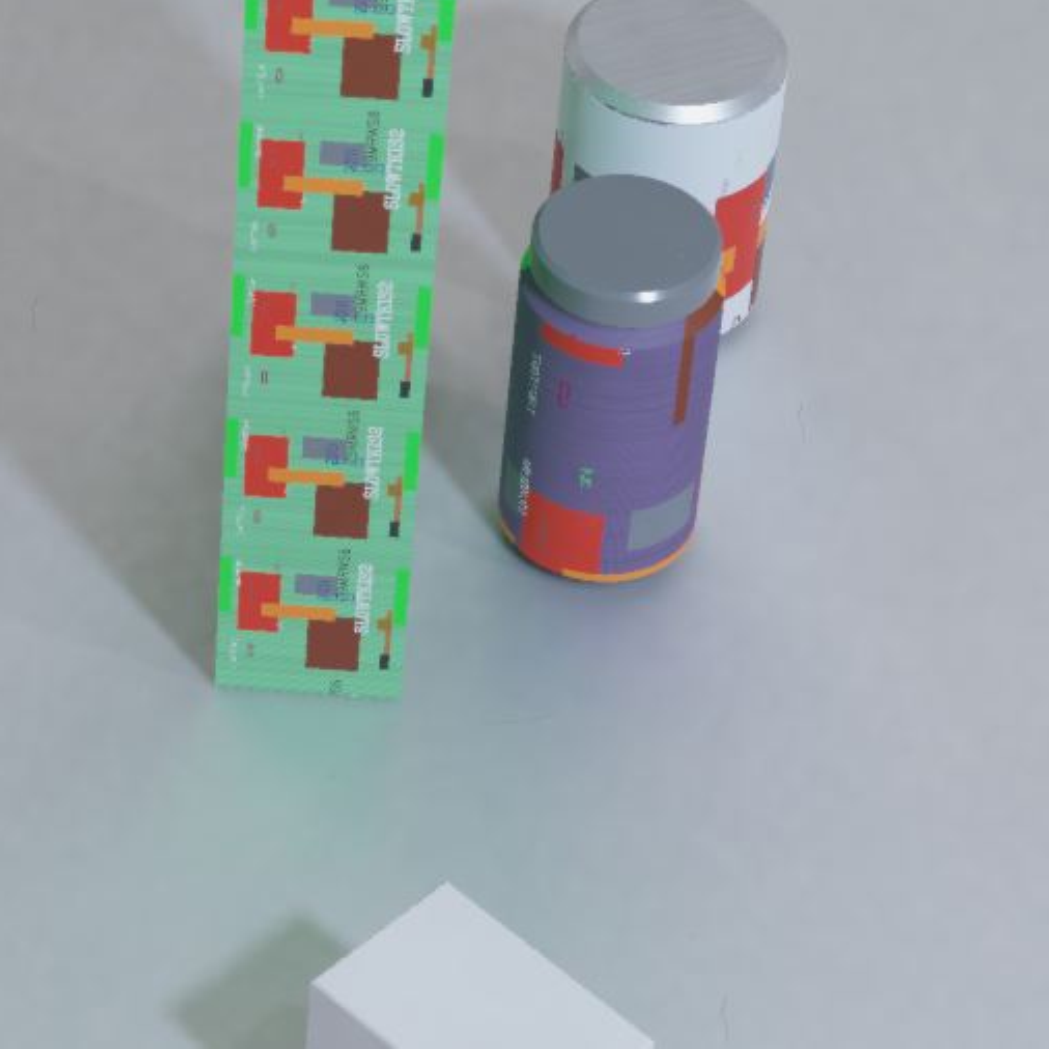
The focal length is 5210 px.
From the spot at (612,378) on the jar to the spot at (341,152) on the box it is 0.17 m.
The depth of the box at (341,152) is 1.51 m.
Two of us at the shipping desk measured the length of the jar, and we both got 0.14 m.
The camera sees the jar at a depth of 1.68 m.
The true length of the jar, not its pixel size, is 0.14 m.
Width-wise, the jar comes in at 0.07 m.
